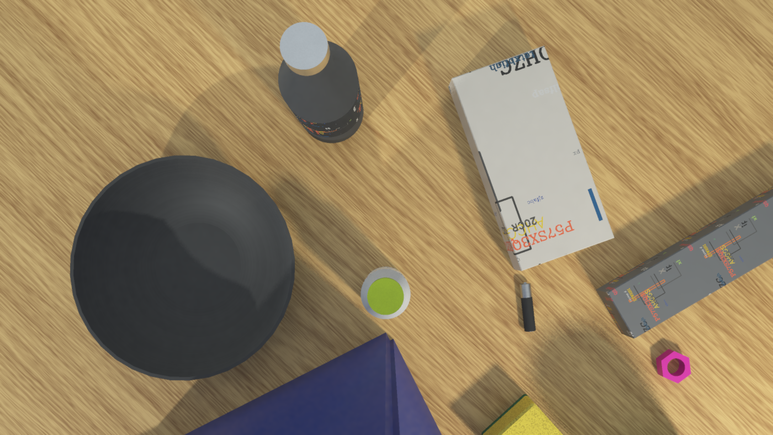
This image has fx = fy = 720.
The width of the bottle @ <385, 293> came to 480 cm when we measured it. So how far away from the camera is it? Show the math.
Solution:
480 cm can't be right, so I'll go by the picture.
Real size ≈ 4.1 cm
Endpoints: (360, 292), (409, 292)
Apparent size = 409 − 360 = 49 px
Depth = focal length × real size ÷ apparent size = 720 × 4.1 ÷ 49 = 60.2 cm
